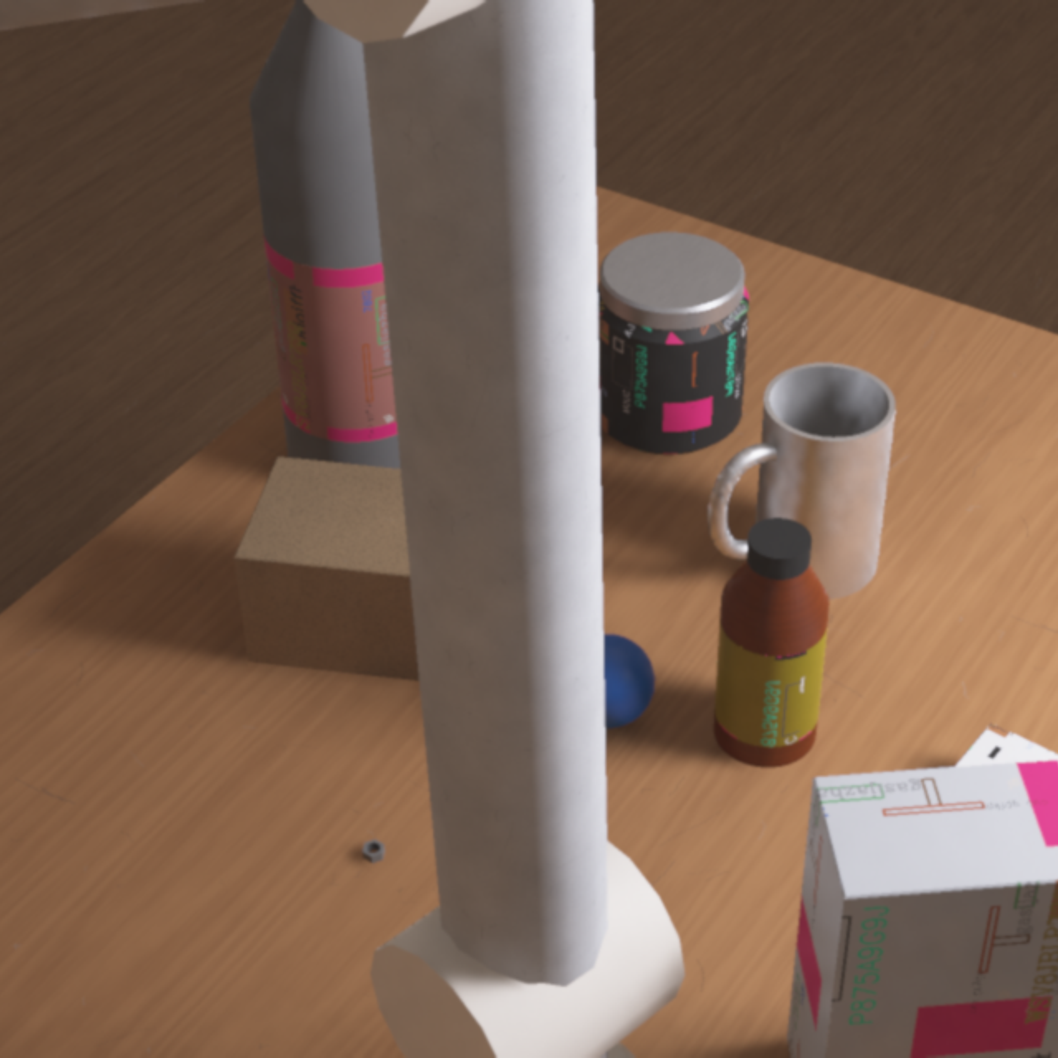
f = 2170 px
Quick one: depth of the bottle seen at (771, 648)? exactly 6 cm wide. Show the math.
Physical span = 6.0 cm, as given
Opposite edges: (719, 638), (823, 647)
Apparent span = √((823 - 719)² + (647 - 638)²) = 104 px
Distance from the camera = focal length · physical span / apparent span = 2170 · 6.0 / 104 = 125.2 cm
